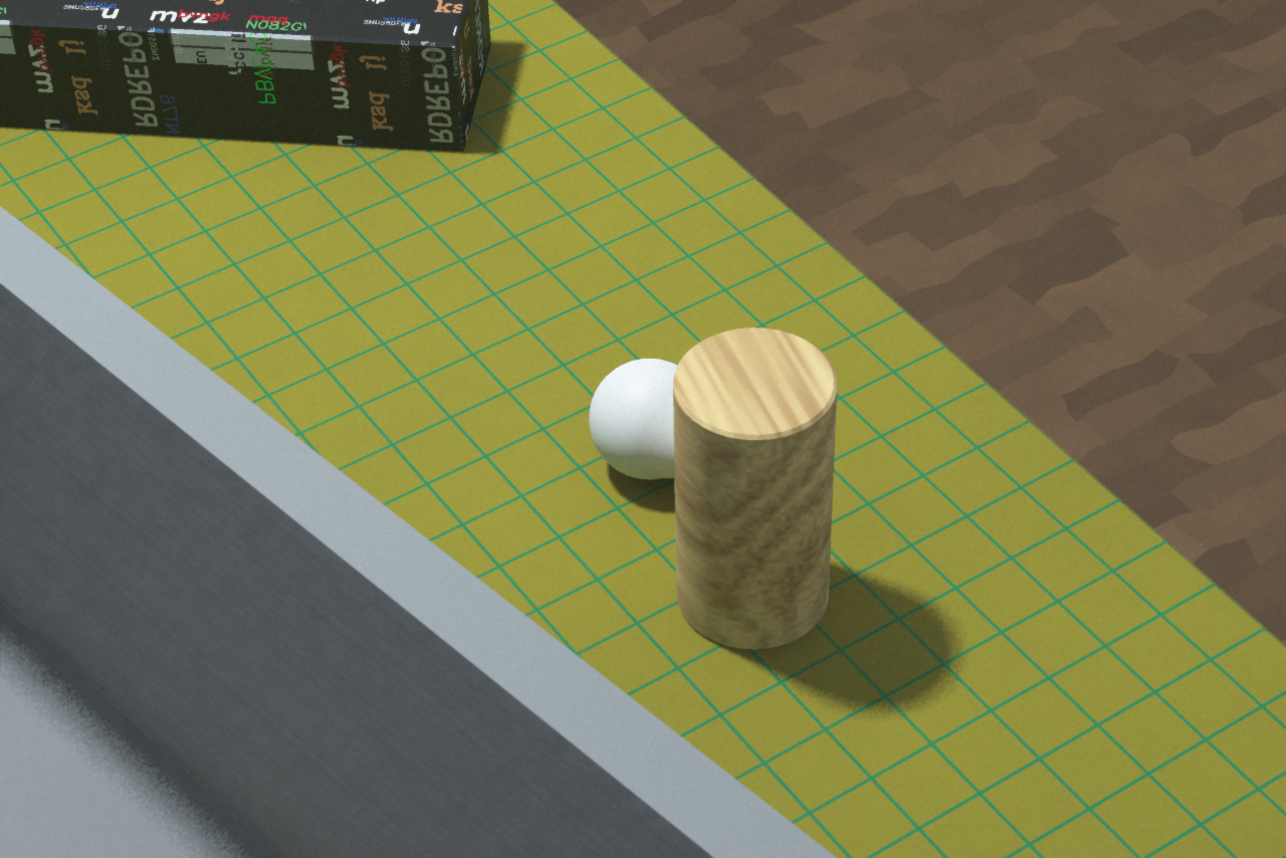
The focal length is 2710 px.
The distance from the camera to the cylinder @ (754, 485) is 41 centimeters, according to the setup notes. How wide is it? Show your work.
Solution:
Distance ≈ 41.0 cm (as stated)
Edge pixels: (675, 488), (832, 488)
Apparent size = 832 - 675 = 157 px
Actual size = distance · apparent size / focal length = 41.0 · 157 / 2710 = 2.4 cm
